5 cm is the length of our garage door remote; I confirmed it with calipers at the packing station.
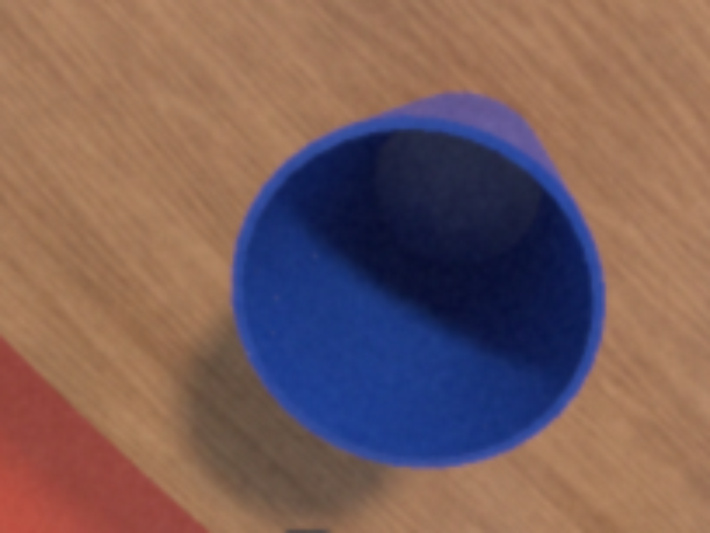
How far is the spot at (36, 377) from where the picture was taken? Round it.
The spot at (36, 377) sits 118 cm from the camera.

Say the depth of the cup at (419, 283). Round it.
The cup at (419, 283) is at a depth of 32 cm.

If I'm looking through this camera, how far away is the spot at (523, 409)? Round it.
Measured from the camera, the spot at (523, 409) is 24 cm away.

